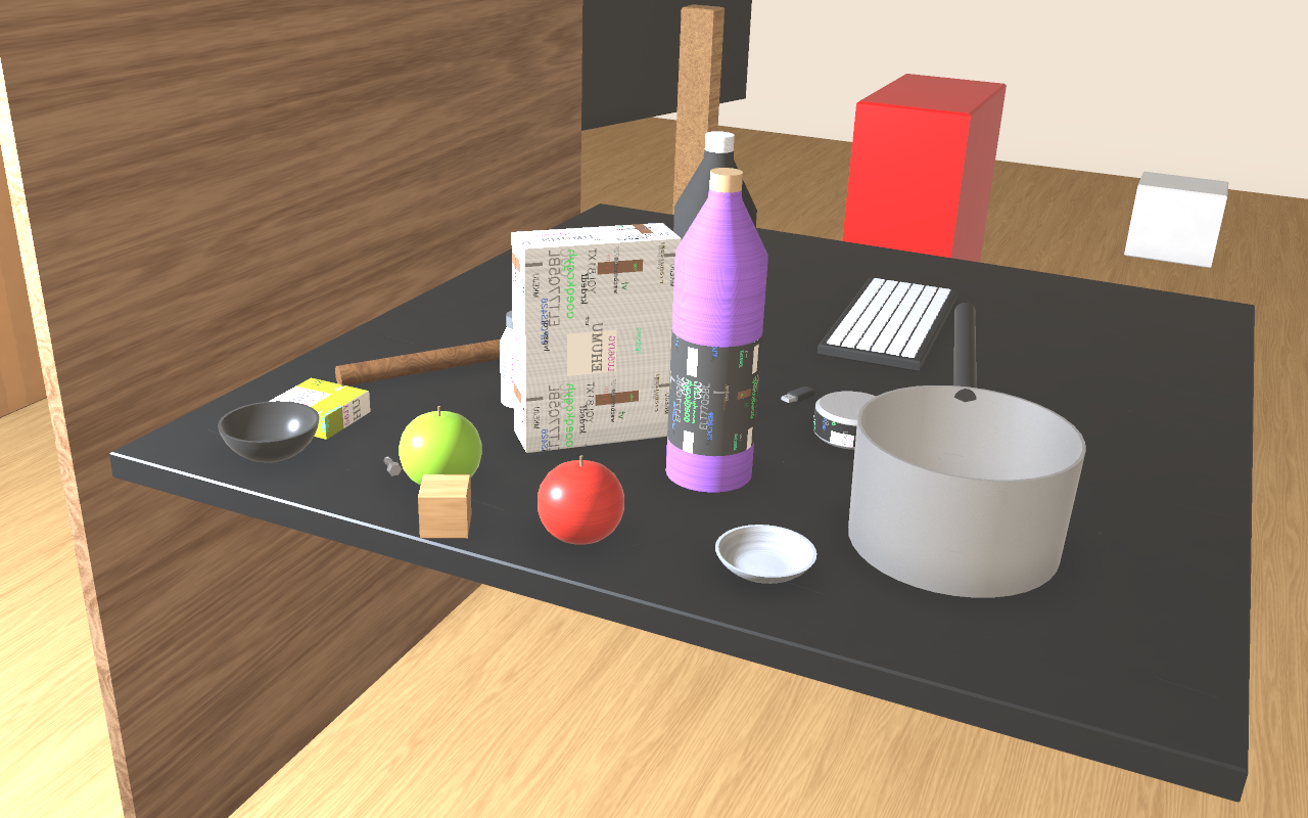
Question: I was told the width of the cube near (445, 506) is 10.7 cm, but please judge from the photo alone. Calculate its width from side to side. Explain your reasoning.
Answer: Distance ≈ 111.9 cm
Edge pixels: (418, 506), (470, 506)
Size in pixels = 470 - 418 = 52 px
Focal length ≈ 1240 px
Actual size = distance · size in pixels / focal length = 111.9 · 52 / 1240 = 4.7 cm
